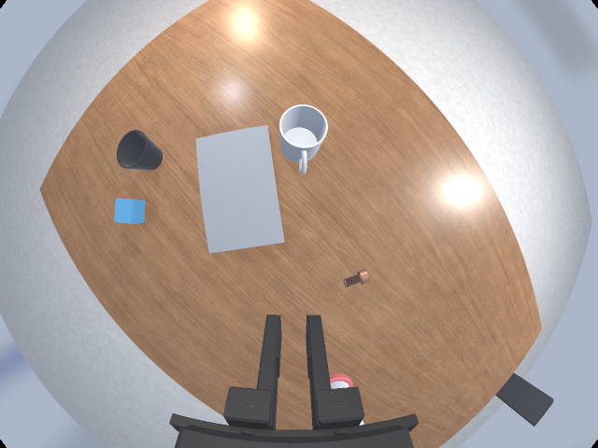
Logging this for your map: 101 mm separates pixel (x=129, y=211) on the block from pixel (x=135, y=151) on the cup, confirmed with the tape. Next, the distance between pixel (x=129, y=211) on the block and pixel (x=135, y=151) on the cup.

101 mm.

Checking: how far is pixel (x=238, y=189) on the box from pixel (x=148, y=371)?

1428 mm.

